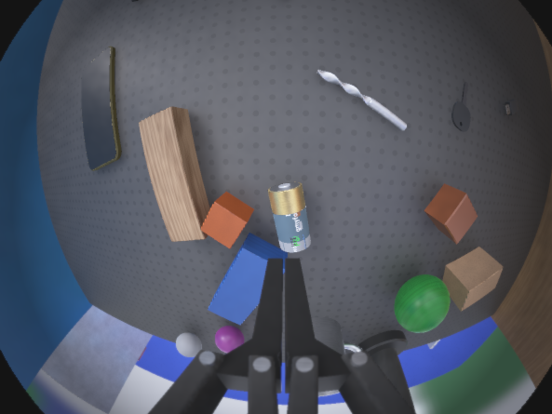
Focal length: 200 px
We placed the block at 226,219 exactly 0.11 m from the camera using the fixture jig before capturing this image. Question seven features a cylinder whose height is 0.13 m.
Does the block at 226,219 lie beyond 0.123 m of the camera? no
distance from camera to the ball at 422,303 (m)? 0.104 m
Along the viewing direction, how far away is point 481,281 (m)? 0.093 m
